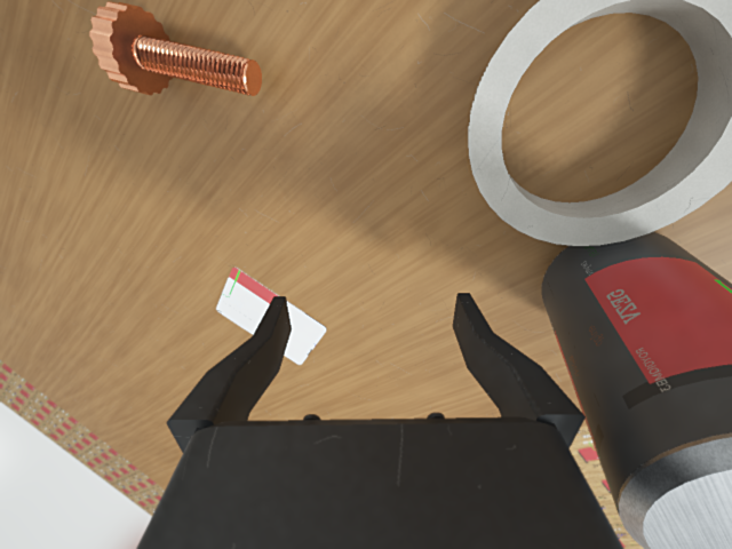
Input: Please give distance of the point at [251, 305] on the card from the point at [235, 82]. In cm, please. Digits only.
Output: 16
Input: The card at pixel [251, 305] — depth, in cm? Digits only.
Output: 25.9
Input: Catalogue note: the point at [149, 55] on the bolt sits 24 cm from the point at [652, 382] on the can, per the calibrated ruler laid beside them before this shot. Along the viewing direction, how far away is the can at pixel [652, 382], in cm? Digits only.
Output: 8.9
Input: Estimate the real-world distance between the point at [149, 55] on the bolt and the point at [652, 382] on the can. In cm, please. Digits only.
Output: 24
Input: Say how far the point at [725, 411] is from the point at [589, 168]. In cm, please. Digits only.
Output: 11.5
